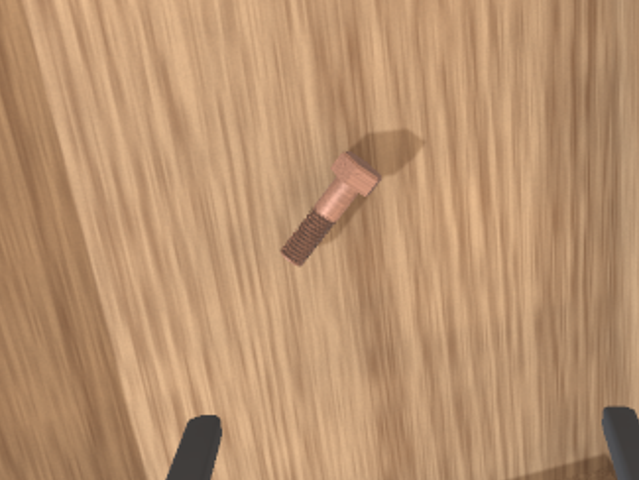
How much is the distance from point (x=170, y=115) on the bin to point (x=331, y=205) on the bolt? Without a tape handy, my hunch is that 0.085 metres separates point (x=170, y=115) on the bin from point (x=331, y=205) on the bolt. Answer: Around 0.049 metres.
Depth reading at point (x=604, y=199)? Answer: Around 0.292 metres.
